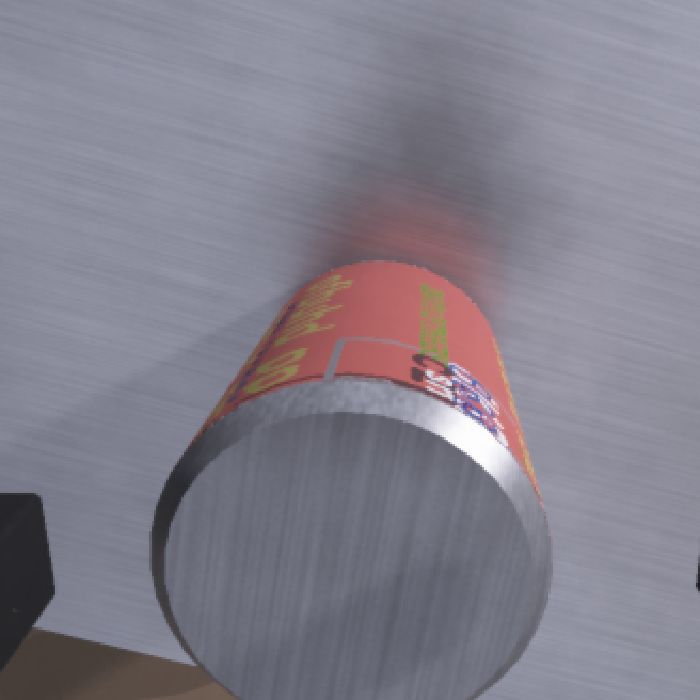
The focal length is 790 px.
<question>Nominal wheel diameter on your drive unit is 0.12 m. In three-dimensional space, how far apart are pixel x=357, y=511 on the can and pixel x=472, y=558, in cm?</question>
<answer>2.2 centimeters</answer>
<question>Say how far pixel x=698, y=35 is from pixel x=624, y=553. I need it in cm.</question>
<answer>16.3 centimeters</answer>
